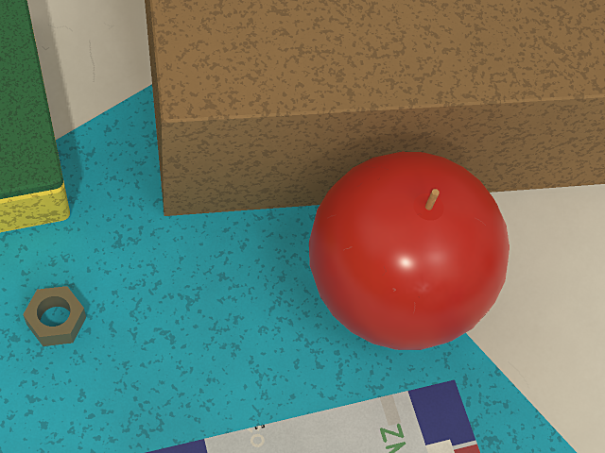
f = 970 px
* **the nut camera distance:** 36.8 centimeters
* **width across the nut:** 2 centimeters
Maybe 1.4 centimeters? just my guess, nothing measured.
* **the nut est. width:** 2 centimeters
